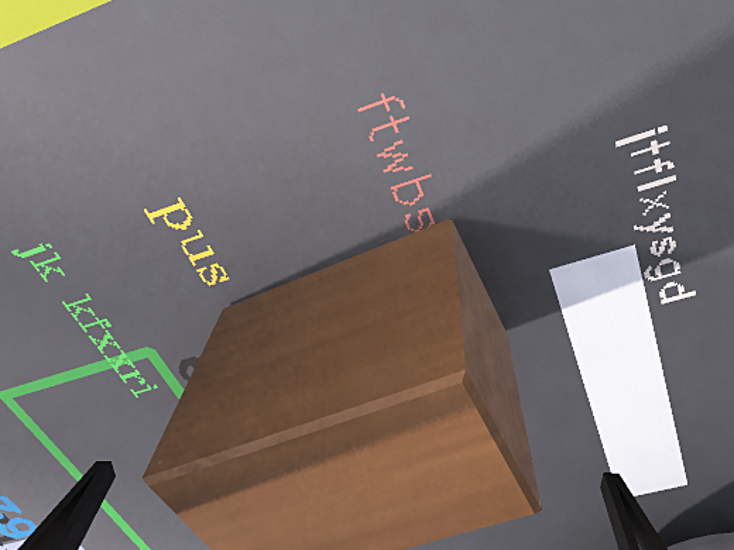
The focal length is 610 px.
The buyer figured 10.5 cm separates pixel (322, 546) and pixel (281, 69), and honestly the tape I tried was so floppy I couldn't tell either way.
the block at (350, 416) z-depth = 9.3 cm
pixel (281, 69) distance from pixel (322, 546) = 8.7 cm
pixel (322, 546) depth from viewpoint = 11 cm
